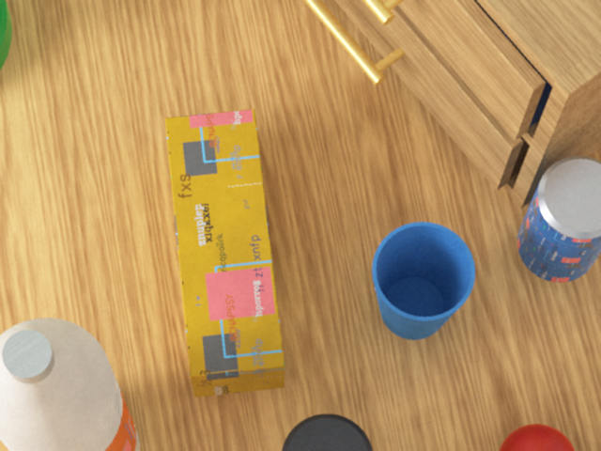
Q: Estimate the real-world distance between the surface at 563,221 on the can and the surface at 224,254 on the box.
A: 25.8cm
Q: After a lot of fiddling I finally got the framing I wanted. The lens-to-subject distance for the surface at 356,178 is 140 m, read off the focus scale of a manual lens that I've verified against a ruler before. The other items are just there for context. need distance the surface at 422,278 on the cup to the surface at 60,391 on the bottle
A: 39.9cm
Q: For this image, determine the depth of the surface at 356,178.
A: 140 m can't be right. It looks like about 138.3cm.
